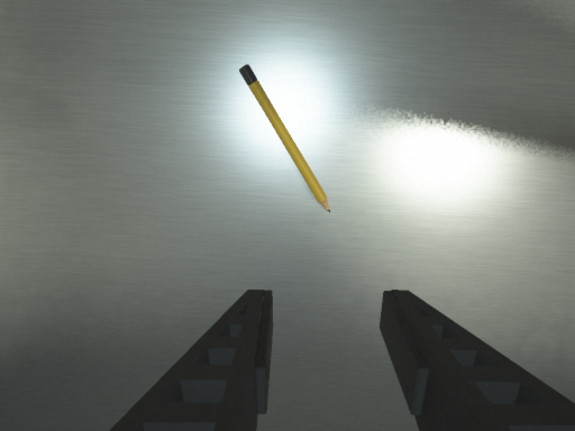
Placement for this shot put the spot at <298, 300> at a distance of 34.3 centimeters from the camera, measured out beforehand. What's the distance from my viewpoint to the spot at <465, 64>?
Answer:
27.4 centimeters
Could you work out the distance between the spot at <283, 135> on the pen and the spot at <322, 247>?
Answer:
11.2 centimeters
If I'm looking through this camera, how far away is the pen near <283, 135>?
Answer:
28.1 centimeters
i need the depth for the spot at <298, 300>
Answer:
34.3 centimeters
